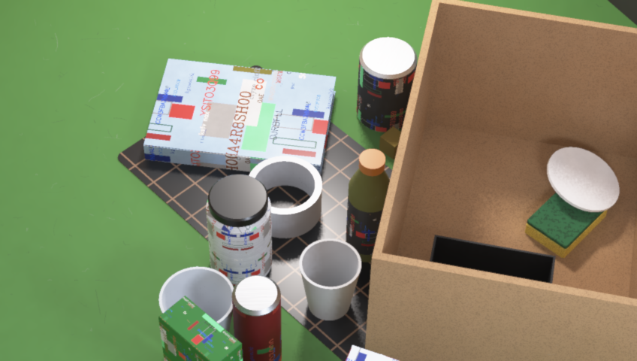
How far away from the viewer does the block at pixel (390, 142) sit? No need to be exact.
177 cm

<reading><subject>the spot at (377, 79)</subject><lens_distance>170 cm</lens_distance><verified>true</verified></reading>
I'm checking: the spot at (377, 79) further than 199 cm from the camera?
no

